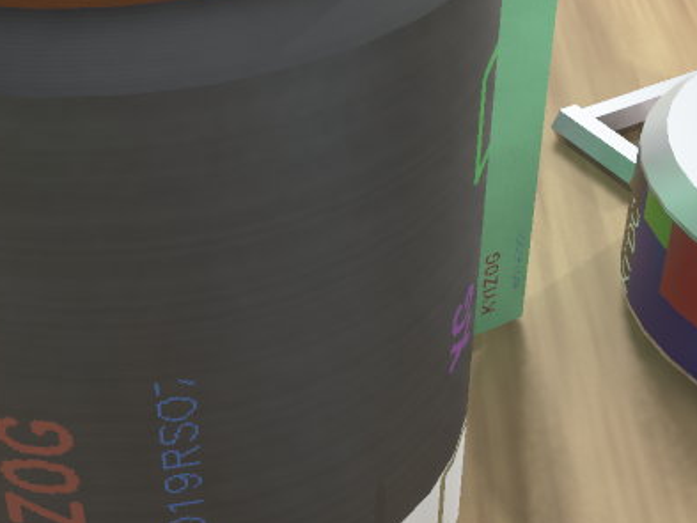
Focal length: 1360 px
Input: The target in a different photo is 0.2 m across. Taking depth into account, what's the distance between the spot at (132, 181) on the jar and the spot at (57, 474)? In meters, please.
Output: 0.04
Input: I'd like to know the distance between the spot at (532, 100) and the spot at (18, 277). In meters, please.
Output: 0.12
